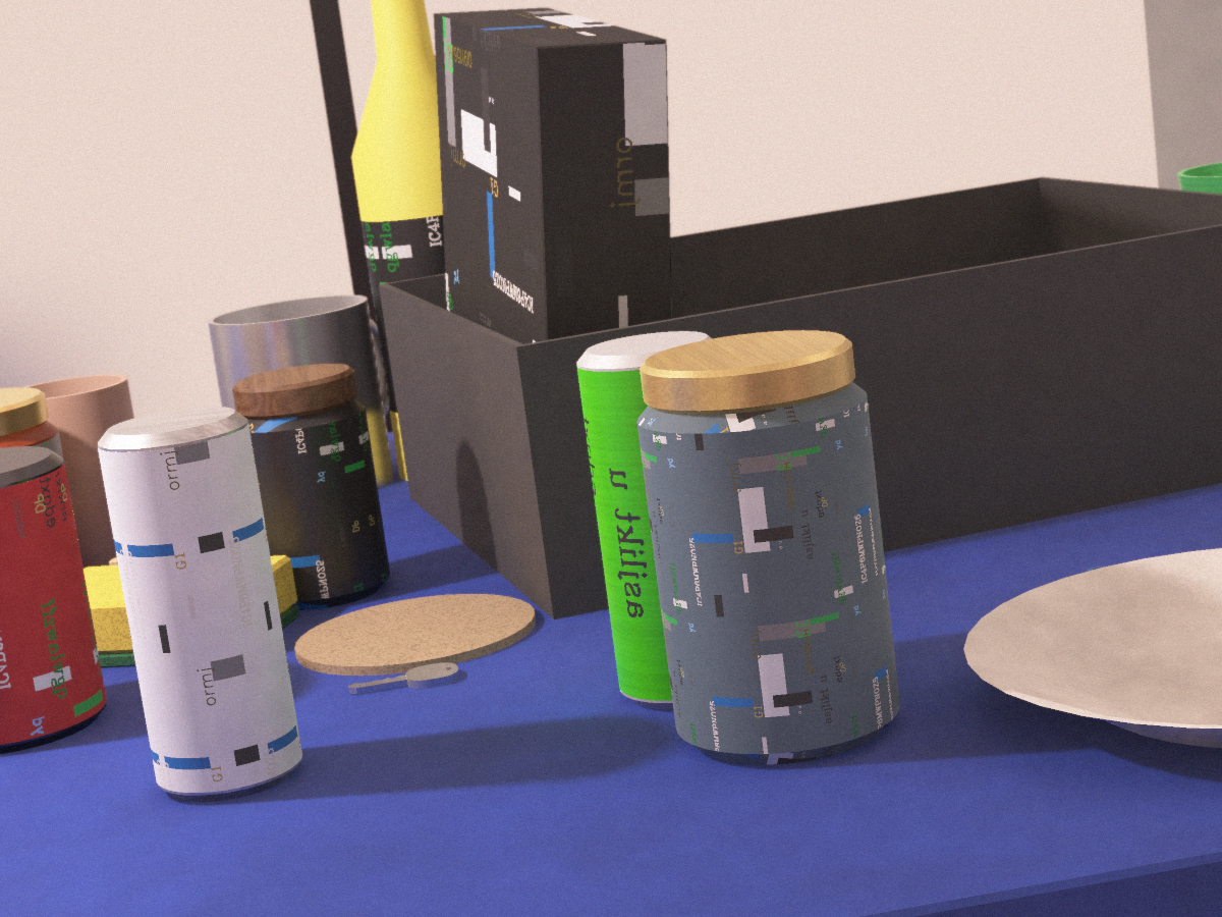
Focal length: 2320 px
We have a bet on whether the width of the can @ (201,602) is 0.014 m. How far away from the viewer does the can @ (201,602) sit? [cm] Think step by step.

True size ≈ 5.2 cm
Opposite edges: (128, 617), (275, 592)
Size in pixels = sqrt((275 - 128)^2 + (617 - 592)^2) = 149 px
Distance from the camera = focal length * true size / size in pixels = 2320 * 5.2 / 149 = 81.0 cm
